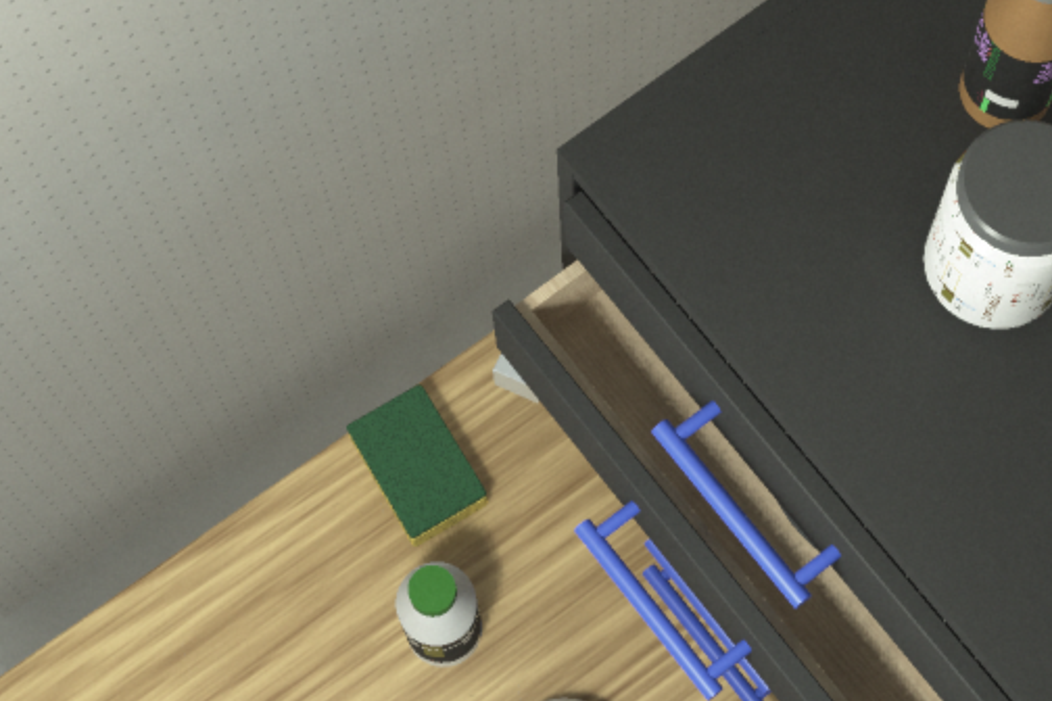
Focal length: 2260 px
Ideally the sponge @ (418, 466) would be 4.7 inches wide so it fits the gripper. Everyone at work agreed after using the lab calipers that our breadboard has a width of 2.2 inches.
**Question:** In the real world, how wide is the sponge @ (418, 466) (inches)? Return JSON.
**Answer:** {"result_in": 2.4}

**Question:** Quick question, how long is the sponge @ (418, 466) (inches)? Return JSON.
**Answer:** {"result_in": 3.8}

